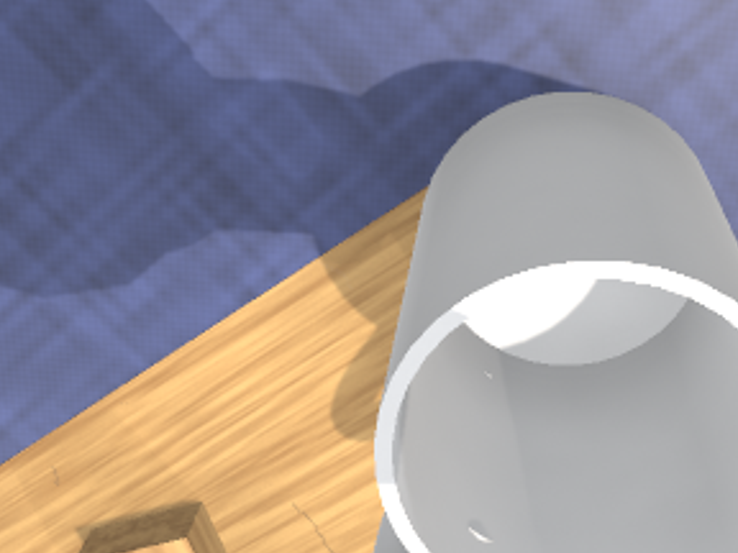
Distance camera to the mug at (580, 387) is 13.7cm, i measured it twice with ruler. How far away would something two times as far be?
27.4cm

